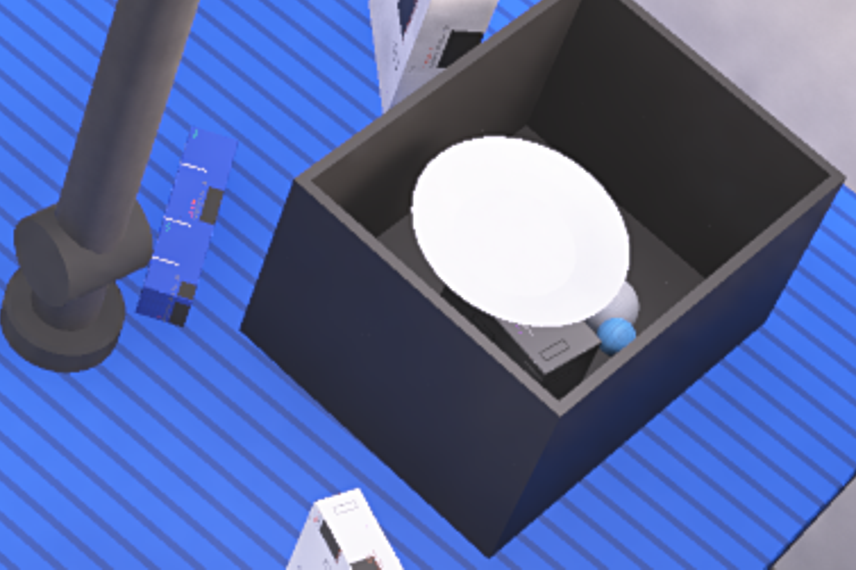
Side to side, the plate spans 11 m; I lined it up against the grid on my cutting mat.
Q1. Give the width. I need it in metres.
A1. About 0.19 m, going by the photo. Is 11 m a typo?

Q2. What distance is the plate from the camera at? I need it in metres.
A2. It's about 3 m away.

